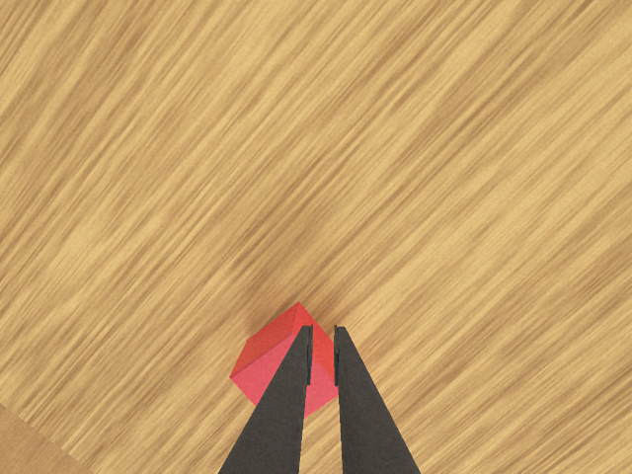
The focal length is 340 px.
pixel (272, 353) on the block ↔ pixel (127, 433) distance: 13.7 cm
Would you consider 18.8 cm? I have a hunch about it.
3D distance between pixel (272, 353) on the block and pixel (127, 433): 13.7 cm
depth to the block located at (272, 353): 16.3 cm
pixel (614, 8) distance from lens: 16.6 cm
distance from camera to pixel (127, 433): 22.1 cm
